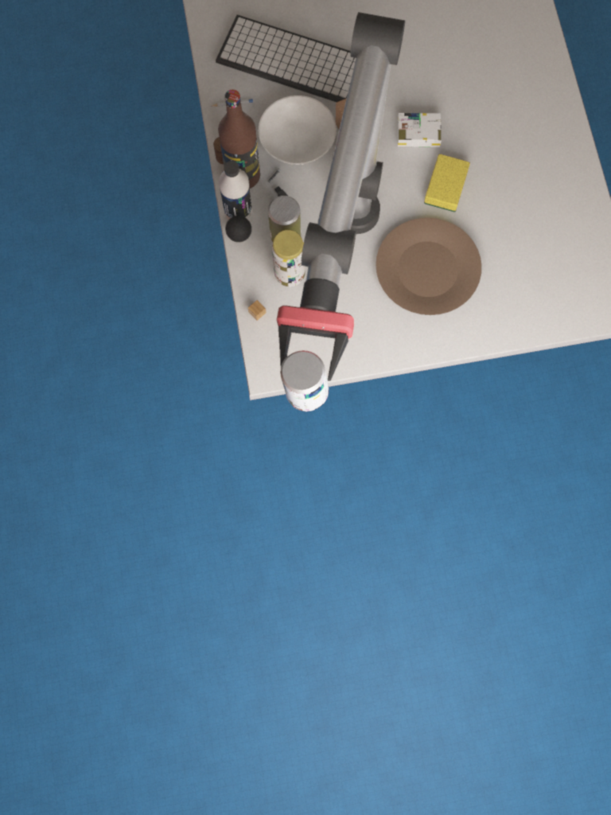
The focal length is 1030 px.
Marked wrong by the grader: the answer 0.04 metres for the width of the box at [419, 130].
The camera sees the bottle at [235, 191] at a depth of 2.09 metres.
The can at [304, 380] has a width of 0.07 metres.
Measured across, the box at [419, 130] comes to 0.09 metres.
